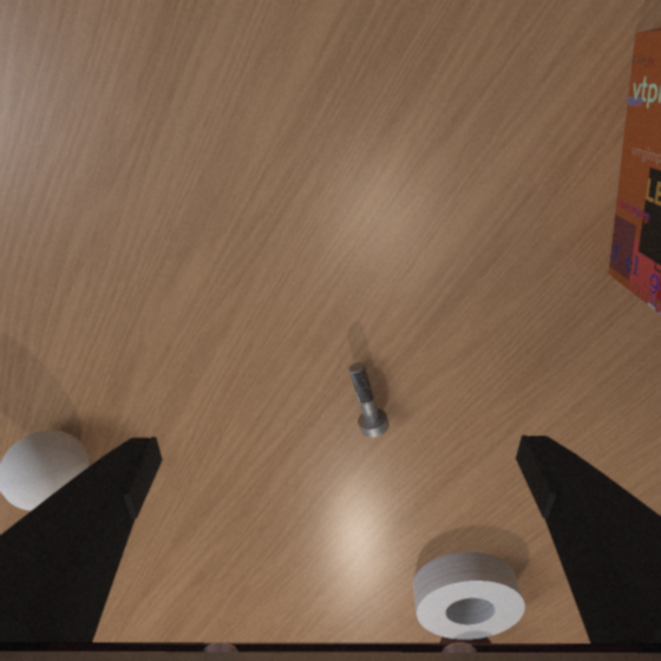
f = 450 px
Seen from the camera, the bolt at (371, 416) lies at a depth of 22cm.
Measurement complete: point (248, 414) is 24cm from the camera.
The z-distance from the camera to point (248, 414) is 24cm.
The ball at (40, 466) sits 22cm from the camera.
